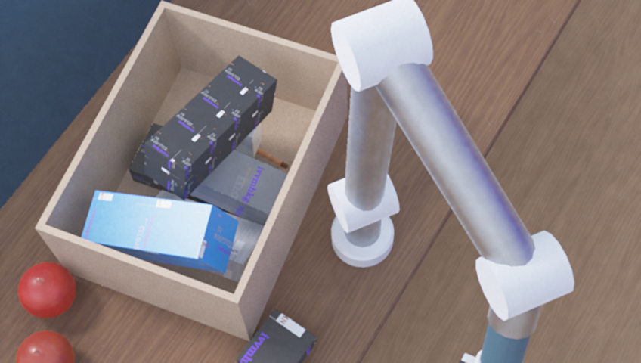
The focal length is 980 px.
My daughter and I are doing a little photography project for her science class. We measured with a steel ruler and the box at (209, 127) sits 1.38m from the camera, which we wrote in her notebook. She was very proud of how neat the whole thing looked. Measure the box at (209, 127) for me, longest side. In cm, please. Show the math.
Distance from the camera ≈ 138.0 cm (from the question)
Endpoints: (155, 180), (264, 71)
Span in pixels = √((264 − 155)² + (180 − 71)²) = 154 px
Real span = distance from the camera × span in pixels ÷ focal length = 138.0 × 154 ÷ 980 = 21.7 cm
